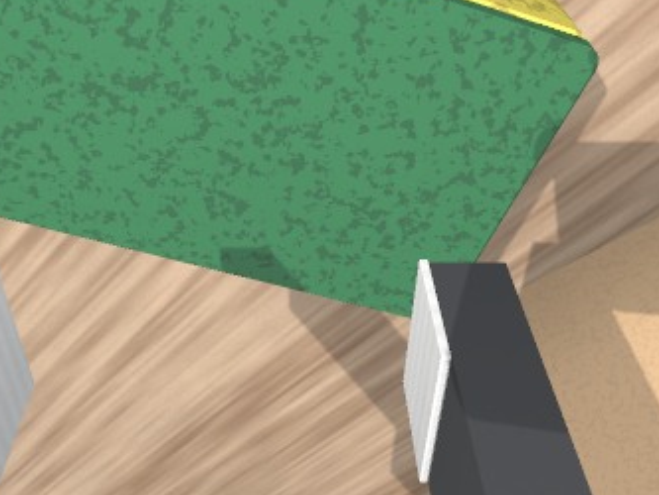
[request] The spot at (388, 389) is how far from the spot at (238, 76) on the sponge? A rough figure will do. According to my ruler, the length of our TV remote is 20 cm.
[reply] 13 cm
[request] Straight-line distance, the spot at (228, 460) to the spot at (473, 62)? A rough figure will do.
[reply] 18 cm
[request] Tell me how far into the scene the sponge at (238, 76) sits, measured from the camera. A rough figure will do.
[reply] 13 cm
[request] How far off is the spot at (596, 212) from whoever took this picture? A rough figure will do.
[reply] 19 cm
